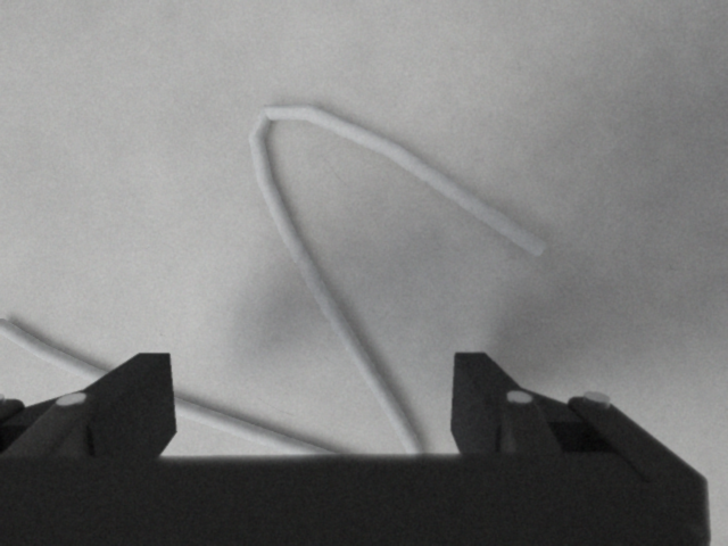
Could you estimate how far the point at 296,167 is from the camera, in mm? 133 millimetres from the camera.
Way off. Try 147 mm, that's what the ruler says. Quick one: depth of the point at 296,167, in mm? It's 147 millimetres away.
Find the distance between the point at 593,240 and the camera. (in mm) The camera is 131 millimetres from the point at 593,240.
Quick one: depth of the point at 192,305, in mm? The camera is 156 millimetres from the point at 192,305.
